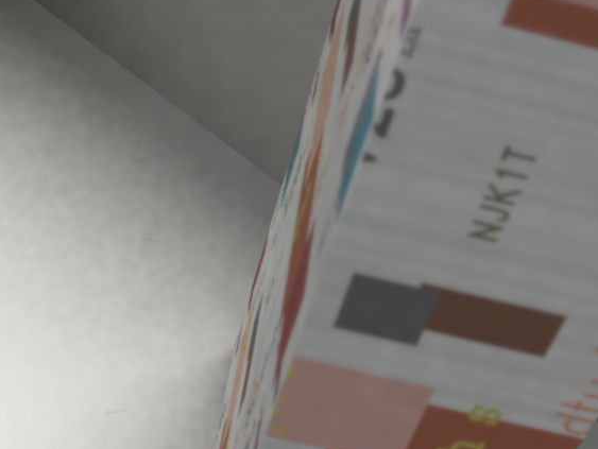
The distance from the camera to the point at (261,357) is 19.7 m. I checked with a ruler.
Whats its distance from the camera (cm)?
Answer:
That 19.7 m doesn't fit this picture. I'd estimate 19.7 centimetres.
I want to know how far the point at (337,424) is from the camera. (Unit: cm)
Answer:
15.8 centimetres from the camera.
